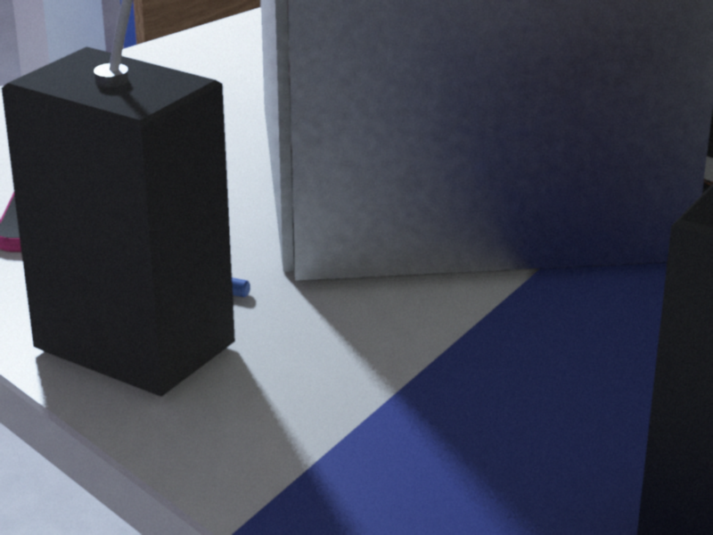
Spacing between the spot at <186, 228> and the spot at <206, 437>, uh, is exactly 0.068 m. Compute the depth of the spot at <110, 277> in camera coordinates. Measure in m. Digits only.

0.502

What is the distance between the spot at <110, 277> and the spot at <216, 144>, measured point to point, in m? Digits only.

0.055

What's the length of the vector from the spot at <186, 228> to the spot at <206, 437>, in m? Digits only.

0.068

